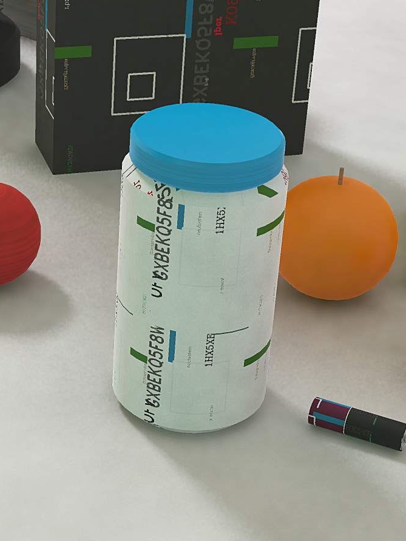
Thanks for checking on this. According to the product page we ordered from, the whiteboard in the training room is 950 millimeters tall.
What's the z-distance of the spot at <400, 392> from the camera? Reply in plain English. In camera coordinates, the spot at <400, 392> has a depth of 753 millimeters.
